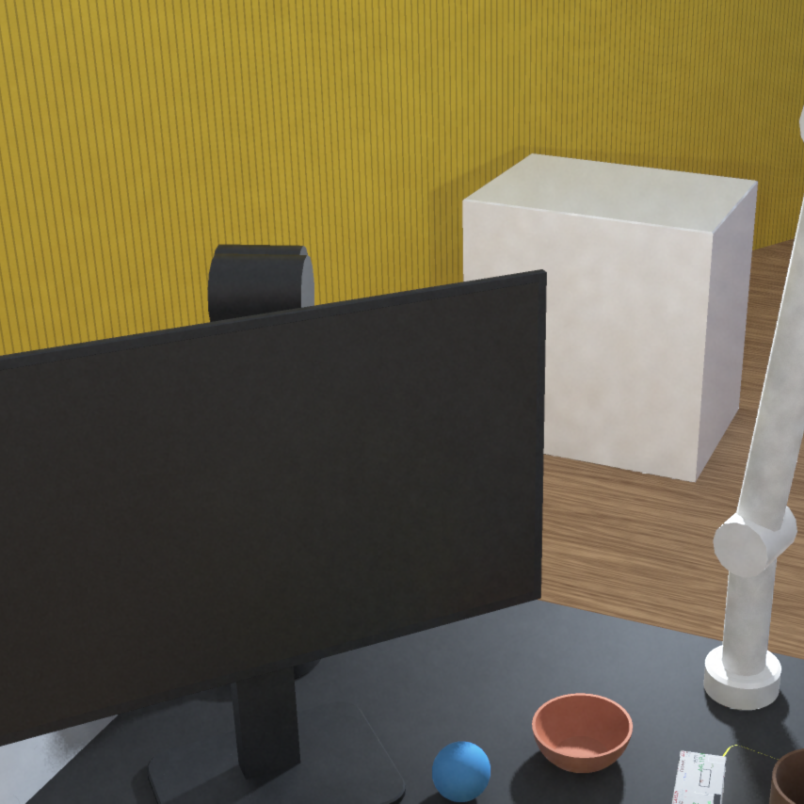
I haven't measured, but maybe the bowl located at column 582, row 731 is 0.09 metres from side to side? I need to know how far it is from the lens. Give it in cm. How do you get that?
True size ≈ 9.9 cm
Edges: (533, 733), (631, 733)
Size in pixels = 631 − 533 = 98 px
Focal length ≈ 1390 px
Distance from the camera = focal length × true size ÷ size in pixels = 1390 × 9.9 ÷ 98 = 140.4 cm
